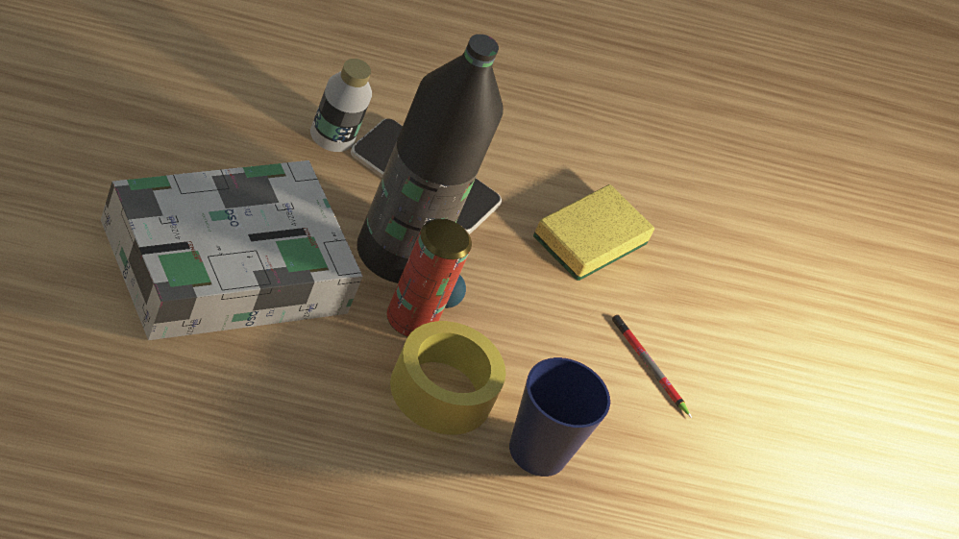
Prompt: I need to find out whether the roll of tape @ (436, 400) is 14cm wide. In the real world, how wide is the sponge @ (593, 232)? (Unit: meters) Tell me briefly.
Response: I'd put it at 0.08 meters.

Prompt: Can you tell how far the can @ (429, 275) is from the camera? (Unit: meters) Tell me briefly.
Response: Estimated at 2.73 meters.

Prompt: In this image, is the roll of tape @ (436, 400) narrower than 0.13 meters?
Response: Yep

